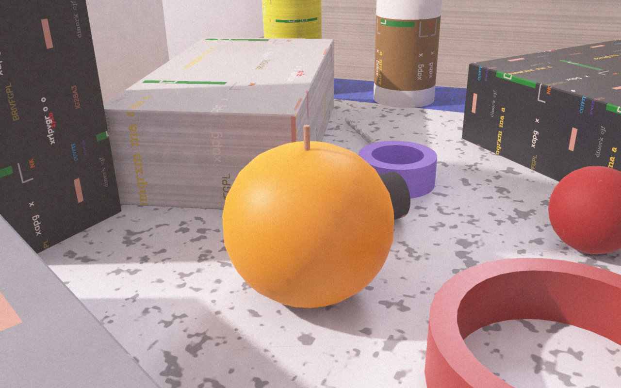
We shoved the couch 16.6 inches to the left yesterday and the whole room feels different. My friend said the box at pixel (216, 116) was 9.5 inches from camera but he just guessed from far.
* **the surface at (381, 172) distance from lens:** 13.8 inches.
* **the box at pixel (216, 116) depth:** 12.6 inches.
